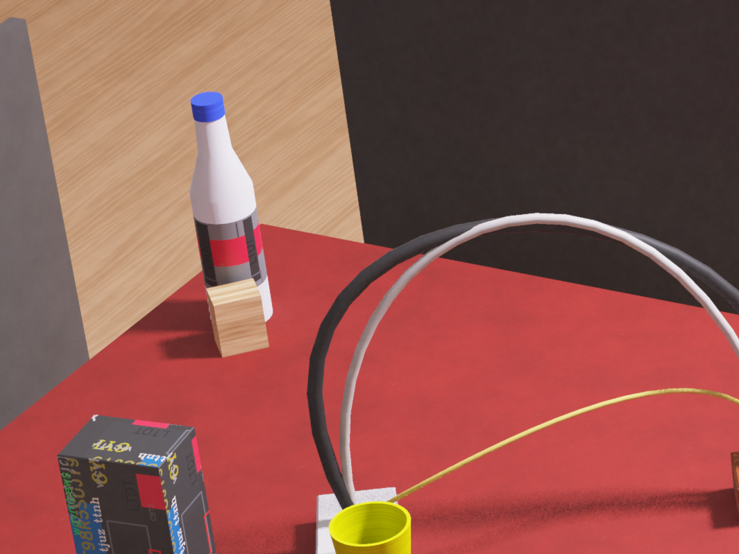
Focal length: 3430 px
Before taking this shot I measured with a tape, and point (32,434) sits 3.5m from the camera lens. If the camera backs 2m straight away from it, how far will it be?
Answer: Going by the figure you gave, it's 5.5m.
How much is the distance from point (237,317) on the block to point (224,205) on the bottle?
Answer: The Euclidean distance from point (237,317) on the block to point (224,205) on the bottle measures 0.12m.
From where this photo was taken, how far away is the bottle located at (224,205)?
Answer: The z-distance from the camera to the bottle located at (224,205) is 3.57m.
